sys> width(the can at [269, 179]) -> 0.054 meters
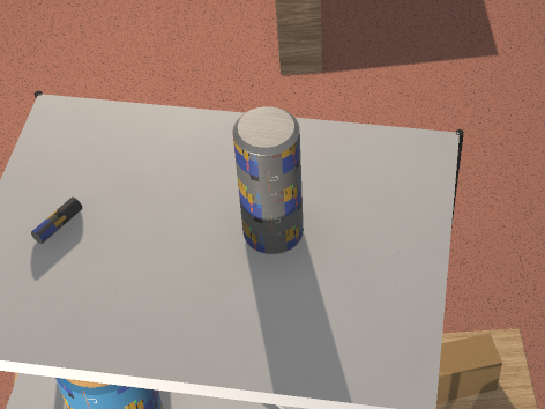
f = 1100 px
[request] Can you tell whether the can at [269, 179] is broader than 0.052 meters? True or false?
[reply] True.
